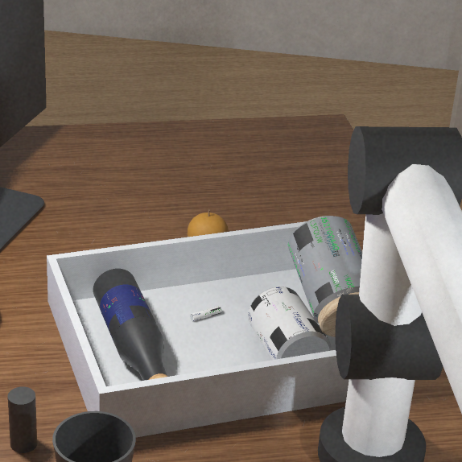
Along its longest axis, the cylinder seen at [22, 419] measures 0.08m.
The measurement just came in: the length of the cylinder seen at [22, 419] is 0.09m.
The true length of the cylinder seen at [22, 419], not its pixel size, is 0.09m.
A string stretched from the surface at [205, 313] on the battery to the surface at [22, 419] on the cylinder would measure 0.4m.
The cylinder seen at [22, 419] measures 0.03m across.
